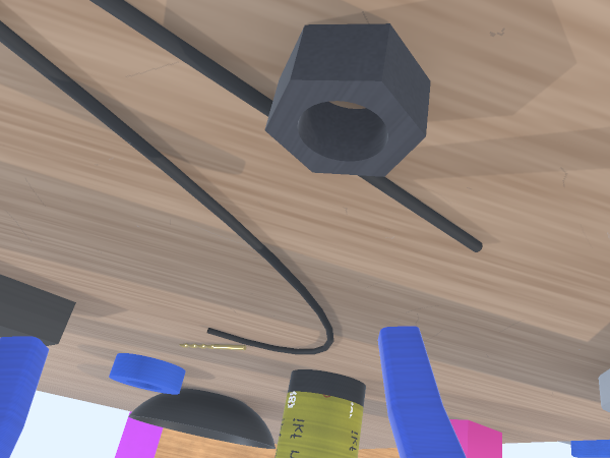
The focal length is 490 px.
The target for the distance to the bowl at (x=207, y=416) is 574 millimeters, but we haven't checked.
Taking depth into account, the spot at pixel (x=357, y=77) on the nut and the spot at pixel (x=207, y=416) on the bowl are 465 millimeters apart.
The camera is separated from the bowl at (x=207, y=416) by 479 millimeters.
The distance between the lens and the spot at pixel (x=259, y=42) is 91 millimeters.
